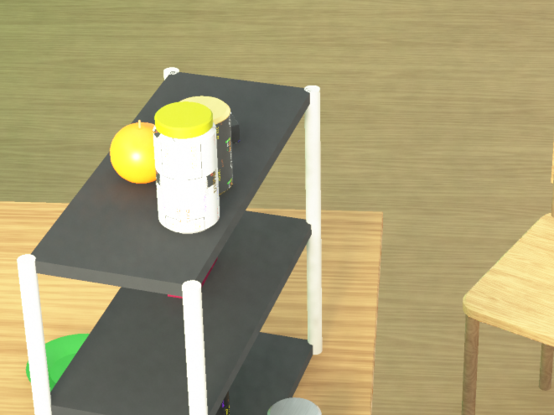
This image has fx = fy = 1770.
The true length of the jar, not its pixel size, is 0.16 m.
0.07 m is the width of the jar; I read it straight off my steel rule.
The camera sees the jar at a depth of 2.02 m.
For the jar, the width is 0.07 m.
